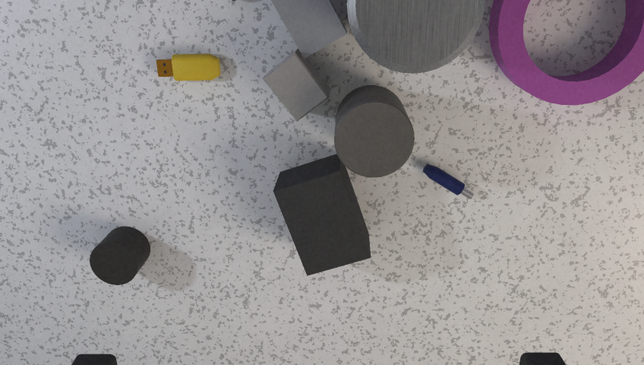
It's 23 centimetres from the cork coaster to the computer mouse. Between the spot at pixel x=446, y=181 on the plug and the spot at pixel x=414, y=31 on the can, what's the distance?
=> They're about 16.7 centimetres apart.
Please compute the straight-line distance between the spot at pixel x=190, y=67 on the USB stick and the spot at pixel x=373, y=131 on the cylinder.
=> About 14.2 centimetres apart.
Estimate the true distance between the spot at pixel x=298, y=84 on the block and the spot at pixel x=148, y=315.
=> My estimate is 25.2 centimetres.
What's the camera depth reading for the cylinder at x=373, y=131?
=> It's 33.9 centimetres away.
